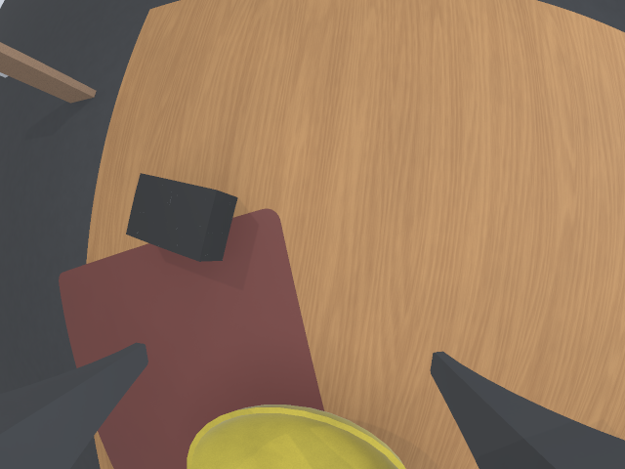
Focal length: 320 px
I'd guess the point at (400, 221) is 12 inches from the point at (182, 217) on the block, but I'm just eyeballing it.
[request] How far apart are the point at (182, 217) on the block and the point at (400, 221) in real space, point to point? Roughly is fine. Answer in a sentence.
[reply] The distance is about 4 inches.
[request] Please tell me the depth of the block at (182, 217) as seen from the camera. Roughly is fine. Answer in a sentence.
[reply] That's 6 inches.
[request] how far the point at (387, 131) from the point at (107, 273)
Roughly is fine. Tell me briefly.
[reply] Somewhere around 8 inches.
